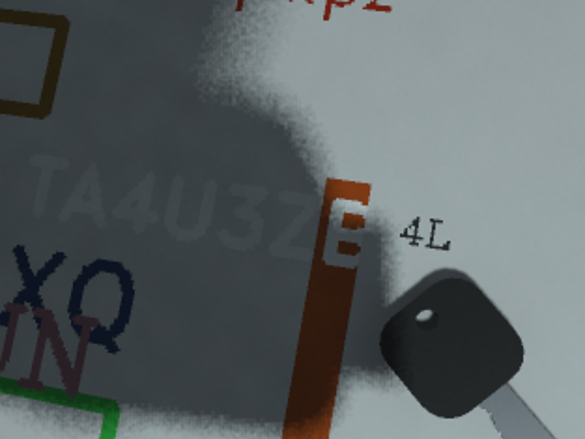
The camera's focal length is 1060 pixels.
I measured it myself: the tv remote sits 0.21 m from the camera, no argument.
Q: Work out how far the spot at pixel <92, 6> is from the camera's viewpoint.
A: approx. 0.216 m
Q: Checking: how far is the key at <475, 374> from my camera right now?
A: approx. 0.19 m
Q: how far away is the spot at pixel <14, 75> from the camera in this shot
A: approx. 0.216 m
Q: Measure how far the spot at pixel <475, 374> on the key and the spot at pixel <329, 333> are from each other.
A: approx. 0.027 m
